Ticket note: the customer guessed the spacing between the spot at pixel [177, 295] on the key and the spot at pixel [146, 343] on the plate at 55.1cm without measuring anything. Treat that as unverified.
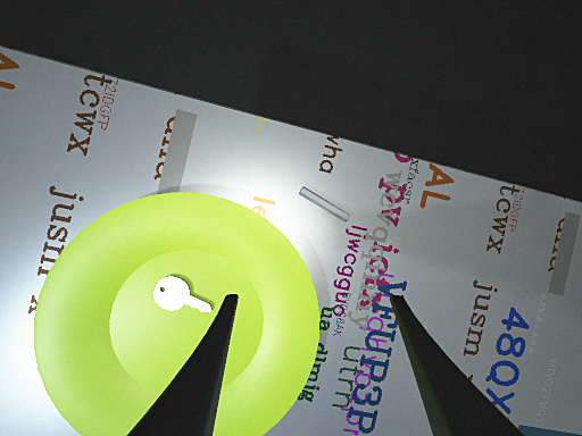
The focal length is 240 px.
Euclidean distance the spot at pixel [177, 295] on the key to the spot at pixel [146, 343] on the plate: 4.4cm
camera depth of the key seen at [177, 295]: 18.1cm
